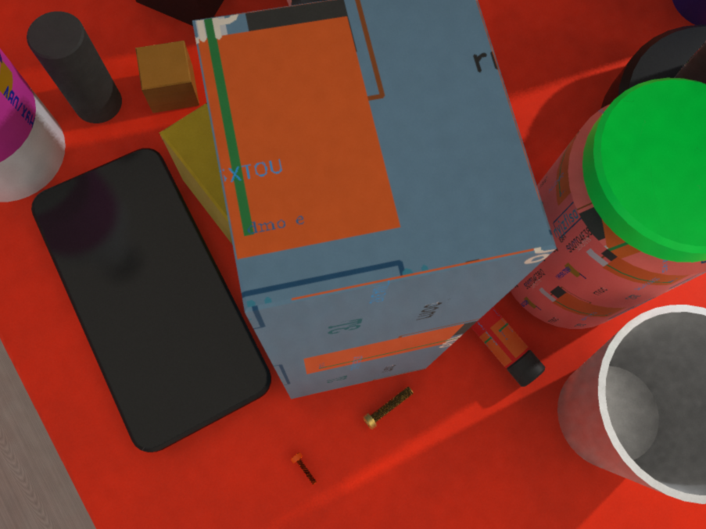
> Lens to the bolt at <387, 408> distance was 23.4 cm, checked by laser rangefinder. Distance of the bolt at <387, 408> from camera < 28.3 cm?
yes
